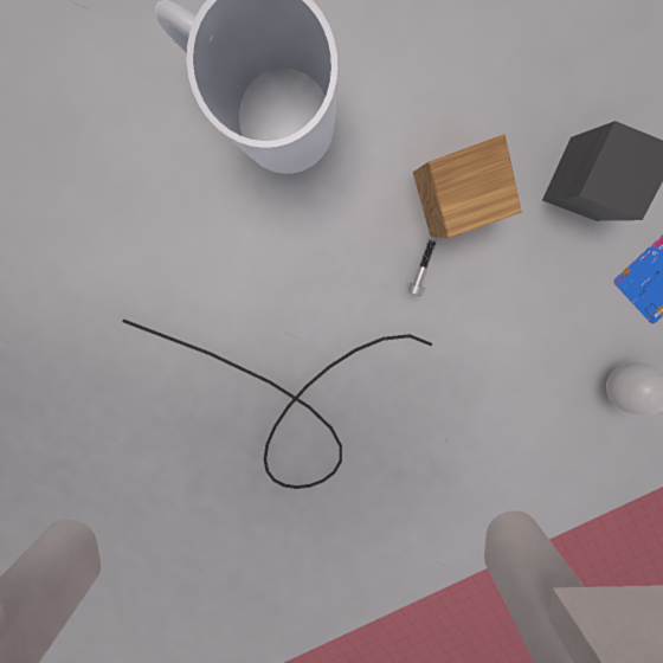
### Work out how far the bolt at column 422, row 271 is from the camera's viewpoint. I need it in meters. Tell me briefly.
0.303 metres, roughly.

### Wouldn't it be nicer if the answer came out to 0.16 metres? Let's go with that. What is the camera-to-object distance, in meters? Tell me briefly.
Depth: 0.303 metres.

